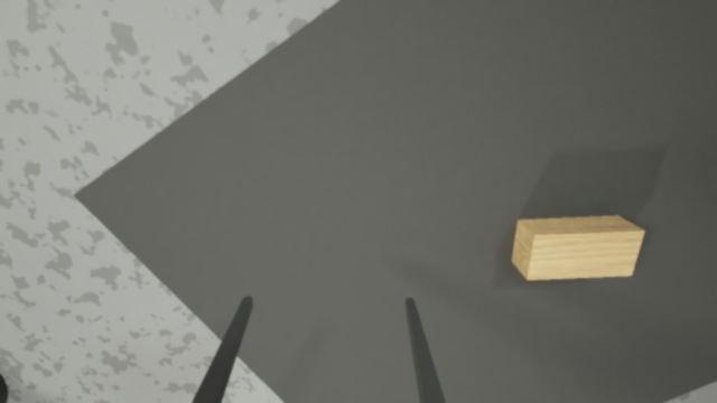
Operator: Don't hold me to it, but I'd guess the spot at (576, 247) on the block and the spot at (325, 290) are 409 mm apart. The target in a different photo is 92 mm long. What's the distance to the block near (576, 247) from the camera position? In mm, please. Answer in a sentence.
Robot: The camera is 205 mm from the block near (576, 247).
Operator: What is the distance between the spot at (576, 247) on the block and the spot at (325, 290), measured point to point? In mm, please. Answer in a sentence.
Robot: I'd say 160 mm.
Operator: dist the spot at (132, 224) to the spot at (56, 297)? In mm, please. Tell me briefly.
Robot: 85 mm
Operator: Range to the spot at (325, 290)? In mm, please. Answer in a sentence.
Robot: I'd estimate 239 mm.
